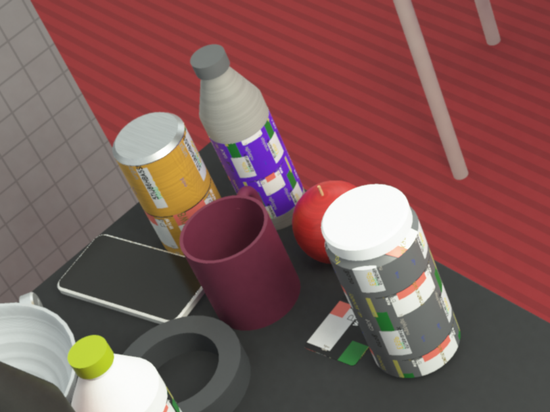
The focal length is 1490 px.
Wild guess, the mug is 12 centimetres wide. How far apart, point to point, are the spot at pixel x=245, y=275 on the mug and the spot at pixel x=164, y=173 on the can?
13 centimetres

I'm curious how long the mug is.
11 centimetres

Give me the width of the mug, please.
7 centimetres

